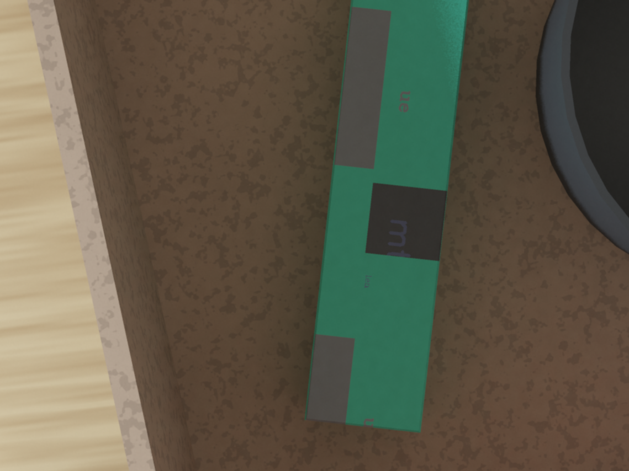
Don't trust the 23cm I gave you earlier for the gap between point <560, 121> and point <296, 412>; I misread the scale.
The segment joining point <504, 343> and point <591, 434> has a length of 5.2cm.
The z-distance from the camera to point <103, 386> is 67.1cm.
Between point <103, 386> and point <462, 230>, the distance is 16.1cm.
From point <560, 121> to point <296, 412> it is 16.8cm.
